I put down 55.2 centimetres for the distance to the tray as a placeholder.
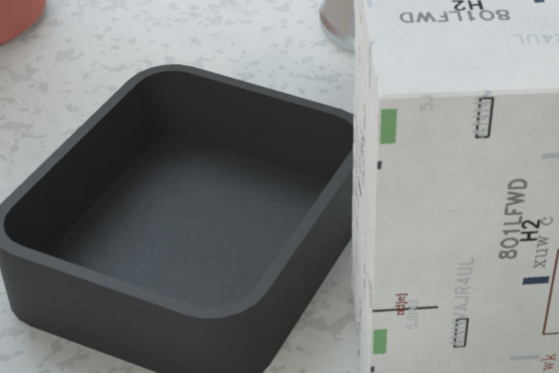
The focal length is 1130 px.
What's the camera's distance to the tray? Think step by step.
Actual size ≈ 10.5 cm
Endpoints: (40, 164), (330, 270)
Size in pixels = √((330 − 40)² + (270 − 164)²) = 309 px
Distance from the camera = focal length × actual size / size in pixels = 1130 × 10.5 / 309 = 38.4 cm
